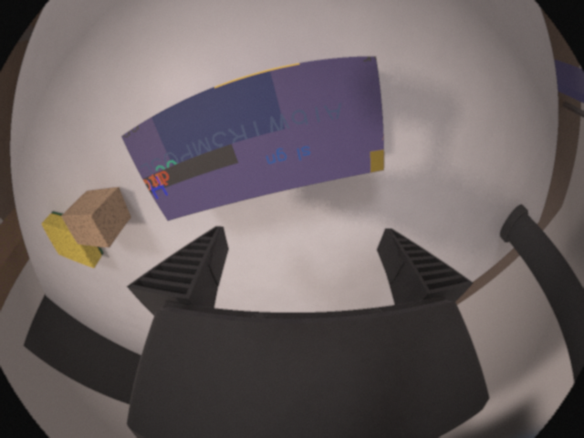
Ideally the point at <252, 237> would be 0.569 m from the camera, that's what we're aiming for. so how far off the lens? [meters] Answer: approximately 0.215 m
